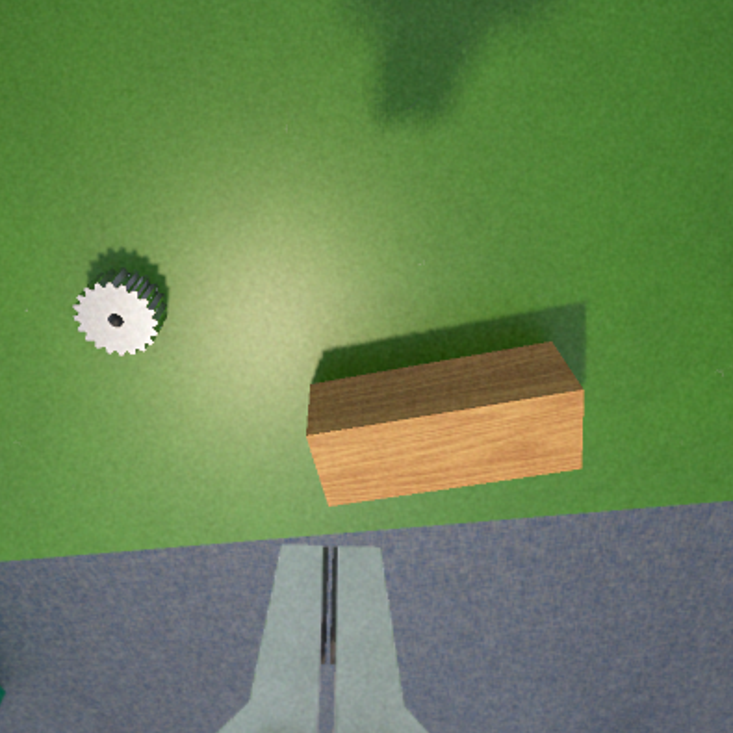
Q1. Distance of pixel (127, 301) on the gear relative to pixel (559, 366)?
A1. around 175 mm

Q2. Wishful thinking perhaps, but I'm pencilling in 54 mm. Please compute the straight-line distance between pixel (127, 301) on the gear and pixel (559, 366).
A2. around 175 mm

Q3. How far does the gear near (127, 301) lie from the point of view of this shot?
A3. around 204 mm

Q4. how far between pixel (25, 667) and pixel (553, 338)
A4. around 2606 mm

